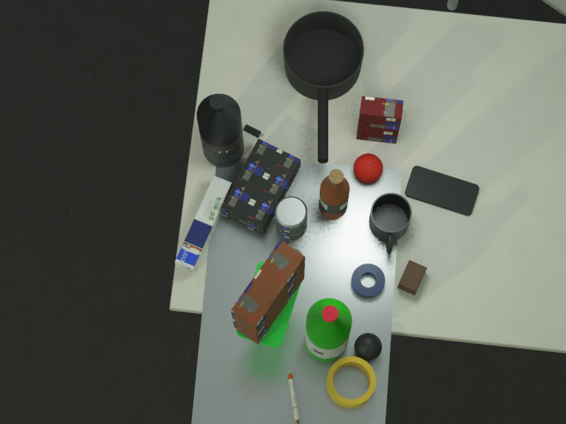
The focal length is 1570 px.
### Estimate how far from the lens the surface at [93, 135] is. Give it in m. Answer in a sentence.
It's roughly 4.32 metres from the lens.

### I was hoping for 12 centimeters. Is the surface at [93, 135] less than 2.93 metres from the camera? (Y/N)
N

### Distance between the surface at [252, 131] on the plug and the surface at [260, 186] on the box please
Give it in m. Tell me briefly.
Roughly 0.15 metres.

